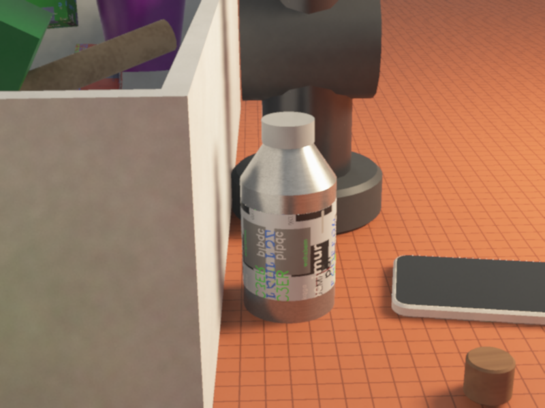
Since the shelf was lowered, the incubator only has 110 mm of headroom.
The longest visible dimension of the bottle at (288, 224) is 123 mm.
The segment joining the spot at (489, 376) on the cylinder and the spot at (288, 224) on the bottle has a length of 135 mm.
